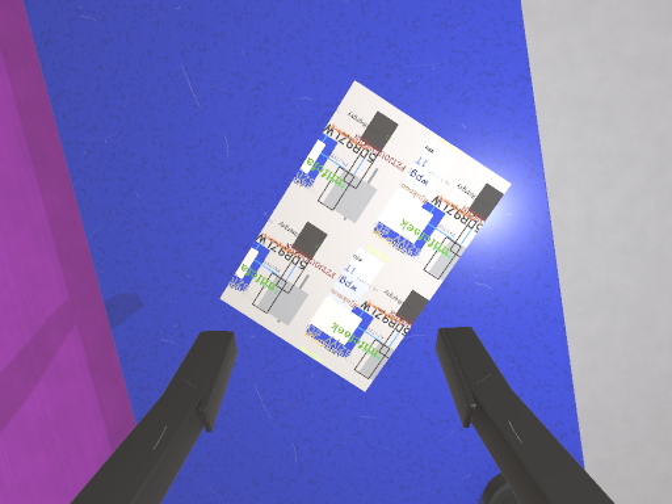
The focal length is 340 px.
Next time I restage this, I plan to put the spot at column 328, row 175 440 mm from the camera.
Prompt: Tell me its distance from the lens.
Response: 394 mm.

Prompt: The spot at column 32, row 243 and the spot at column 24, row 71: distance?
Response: 306 mm.

